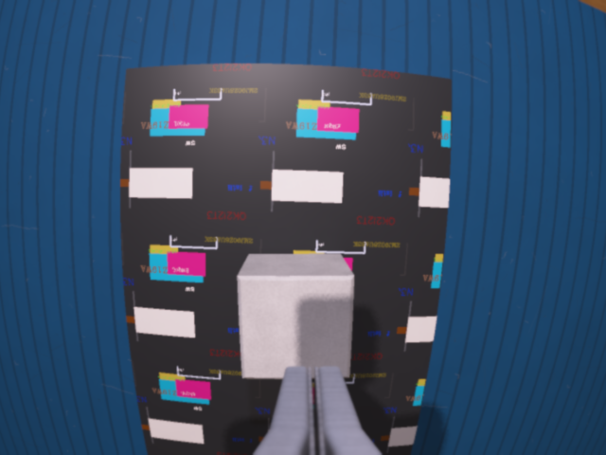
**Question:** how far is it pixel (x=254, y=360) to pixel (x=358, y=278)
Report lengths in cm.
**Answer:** About 7.1 cm.

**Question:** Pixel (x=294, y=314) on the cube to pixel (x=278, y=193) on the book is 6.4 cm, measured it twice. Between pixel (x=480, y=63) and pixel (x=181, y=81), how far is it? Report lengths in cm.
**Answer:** About 18.3 cm.

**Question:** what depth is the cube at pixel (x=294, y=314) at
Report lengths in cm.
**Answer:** About 14.6 cm.

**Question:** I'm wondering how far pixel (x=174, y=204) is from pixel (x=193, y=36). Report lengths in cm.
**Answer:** About 10.7 cm.

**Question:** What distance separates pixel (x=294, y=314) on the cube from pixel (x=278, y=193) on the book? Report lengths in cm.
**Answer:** 6.4 cm.

